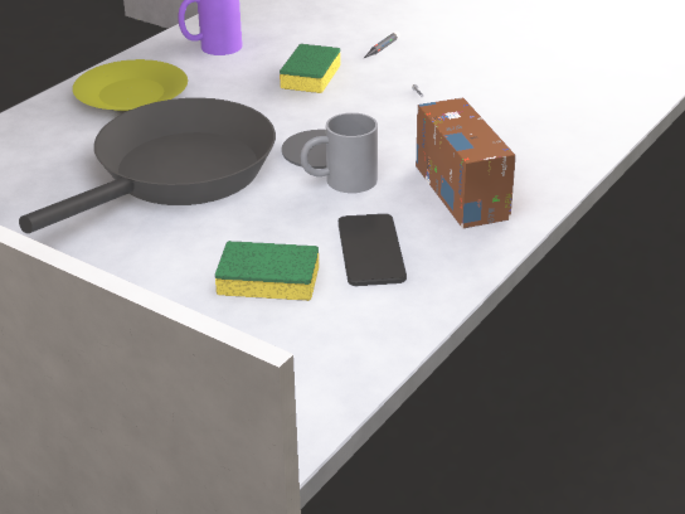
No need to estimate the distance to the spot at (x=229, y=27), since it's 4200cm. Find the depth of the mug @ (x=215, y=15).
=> 183.2cm.
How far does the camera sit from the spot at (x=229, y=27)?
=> I think there's been a mix-up: it looks like 184.9cm, not 4200cm.
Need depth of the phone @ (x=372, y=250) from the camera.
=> 139.2cm.
